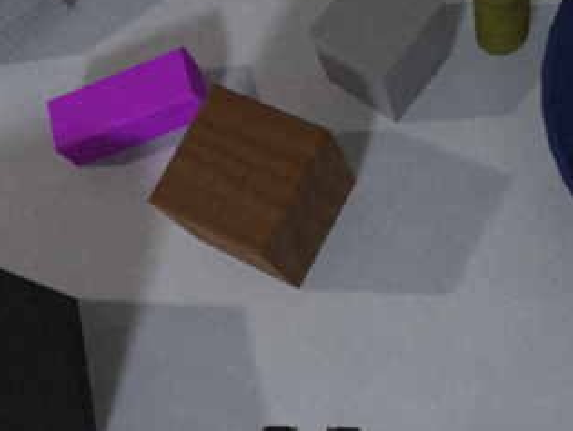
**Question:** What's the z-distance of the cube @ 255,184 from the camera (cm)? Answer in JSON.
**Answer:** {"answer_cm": 23.7}

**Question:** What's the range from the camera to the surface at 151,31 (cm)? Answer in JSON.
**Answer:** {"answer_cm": 32.6}

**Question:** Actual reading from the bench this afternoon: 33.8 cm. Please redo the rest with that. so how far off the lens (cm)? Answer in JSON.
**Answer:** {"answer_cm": 33.8}

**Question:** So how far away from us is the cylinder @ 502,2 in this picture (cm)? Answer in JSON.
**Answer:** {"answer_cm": 25.6}

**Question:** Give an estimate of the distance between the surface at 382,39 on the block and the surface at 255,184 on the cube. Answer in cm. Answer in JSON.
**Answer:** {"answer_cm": 7}

